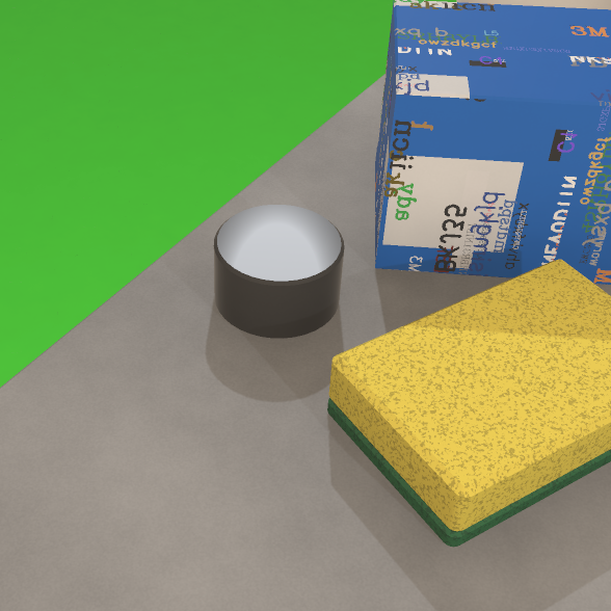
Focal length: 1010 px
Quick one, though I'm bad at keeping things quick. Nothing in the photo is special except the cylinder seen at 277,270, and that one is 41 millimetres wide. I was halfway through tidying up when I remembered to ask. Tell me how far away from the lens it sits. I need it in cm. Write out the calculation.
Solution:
Real size: about 4.1 cm (given)
Edges: (214, 271), (341, 271)
Size in pixels = 341 - 214 = 127 px
Depth = focal length * real size / size in pixels = 1010 * 4.1 / 127 = 32.6 cm
